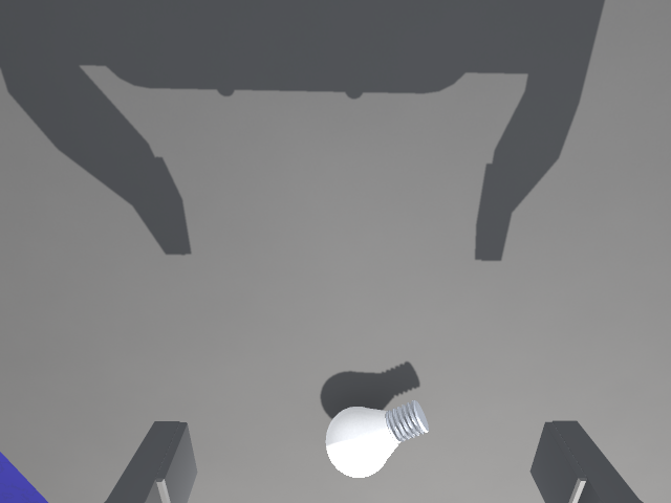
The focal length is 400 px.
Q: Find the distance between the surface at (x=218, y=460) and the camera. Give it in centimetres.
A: 20.5 cm
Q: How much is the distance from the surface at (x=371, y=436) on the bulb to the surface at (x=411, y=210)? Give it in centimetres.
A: 9.5 cm
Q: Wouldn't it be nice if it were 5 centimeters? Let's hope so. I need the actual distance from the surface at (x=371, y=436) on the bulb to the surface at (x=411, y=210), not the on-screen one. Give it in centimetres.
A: 9.5 cm
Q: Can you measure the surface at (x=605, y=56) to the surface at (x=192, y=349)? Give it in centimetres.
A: 18.6 cm
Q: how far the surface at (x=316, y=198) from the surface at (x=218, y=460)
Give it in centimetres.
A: 15 cm
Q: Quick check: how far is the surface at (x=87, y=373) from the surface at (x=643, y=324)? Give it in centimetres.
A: 24.2 cm
